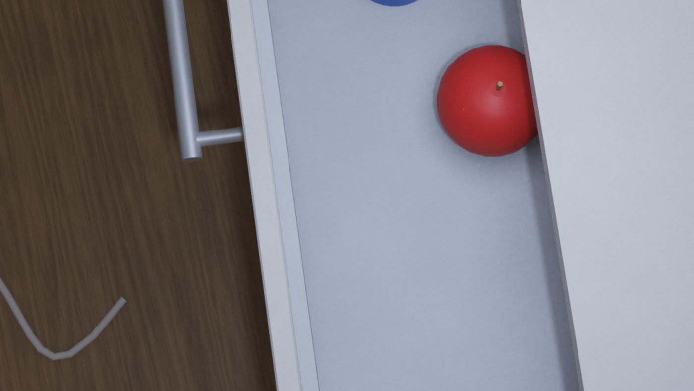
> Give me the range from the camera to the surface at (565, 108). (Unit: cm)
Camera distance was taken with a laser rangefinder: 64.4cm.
64.4cm.
